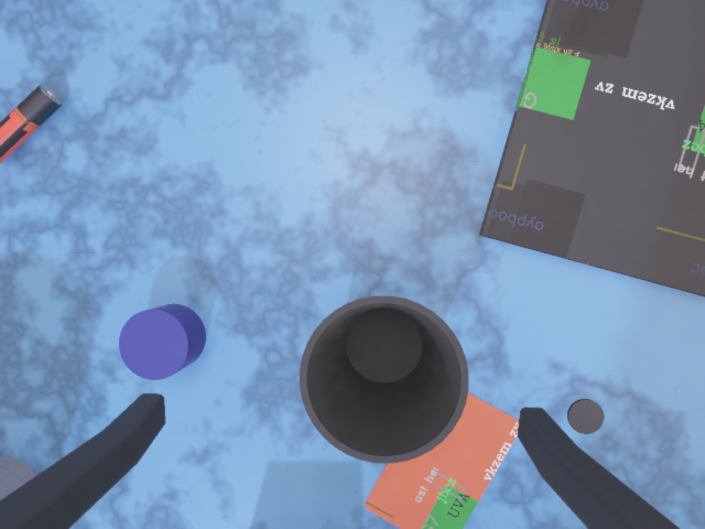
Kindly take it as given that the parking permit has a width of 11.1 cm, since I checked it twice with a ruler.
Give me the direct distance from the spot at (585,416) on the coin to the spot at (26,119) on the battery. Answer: 34.6 cm
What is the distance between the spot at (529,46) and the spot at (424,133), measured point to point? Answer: 7.2 cm
